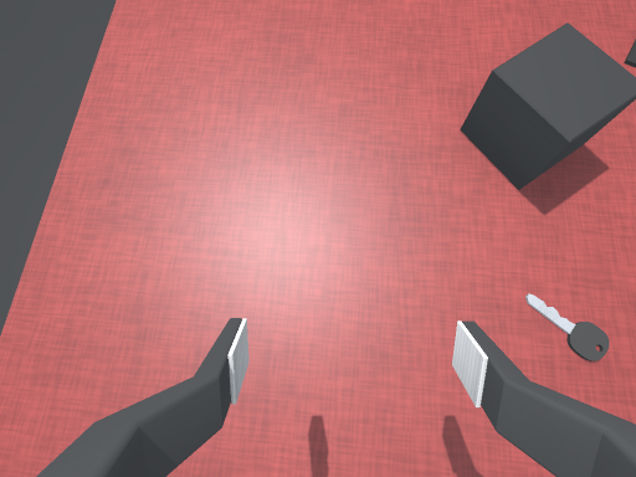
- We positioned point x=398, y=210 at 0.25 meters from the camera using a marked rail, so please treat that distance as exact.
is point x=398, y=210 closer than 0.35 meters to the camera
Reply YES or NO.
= YES
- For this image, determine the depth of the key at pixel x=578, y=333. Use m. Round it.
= 0.22
